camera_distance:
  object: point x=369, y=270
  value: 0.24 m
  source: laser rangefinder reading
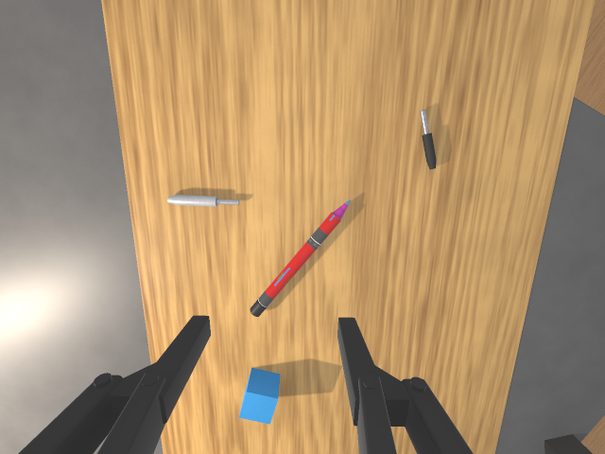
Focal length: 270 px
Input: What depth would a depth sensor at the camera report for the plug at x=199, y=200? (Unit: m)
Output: 0.21 m
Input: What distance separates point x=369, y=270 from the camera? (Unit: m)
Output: 0.24 m
